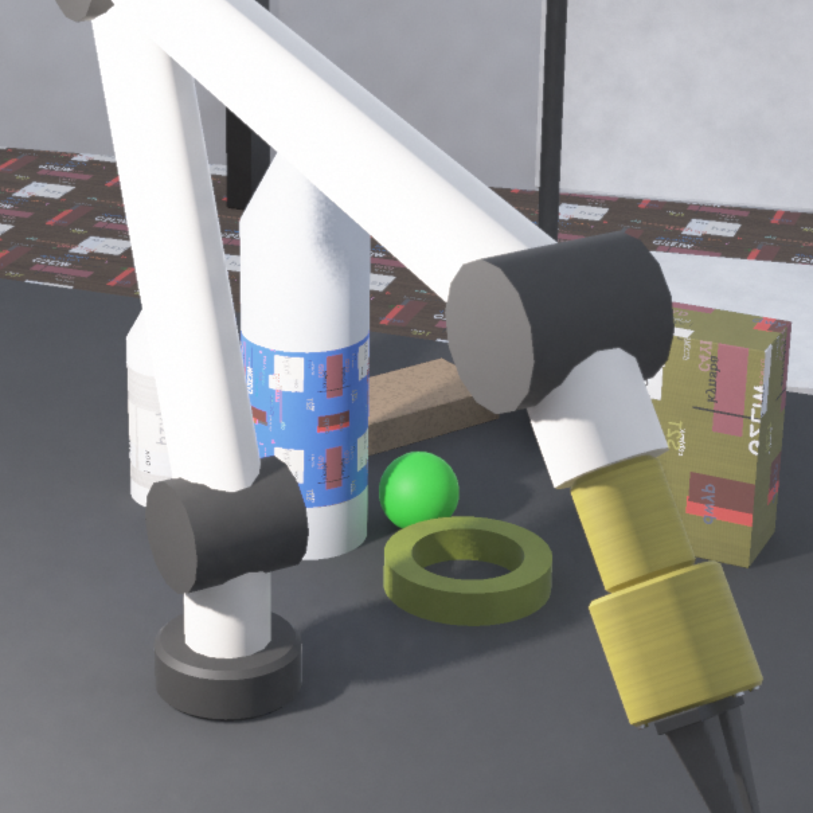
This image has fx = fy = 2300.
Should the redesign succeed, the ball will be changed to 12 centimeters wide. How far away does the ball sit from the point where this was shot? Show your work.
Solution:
True size ≈ 5.5 cm
Edge pixels: (379, 497), (456, 478)
Apparent size = √((456 - 379)² + (497 - 478)²) = 79 px
Distance from the camera = focal length · true size / apparent size = 2300 · 5.5 / 79 = 160.1 cm
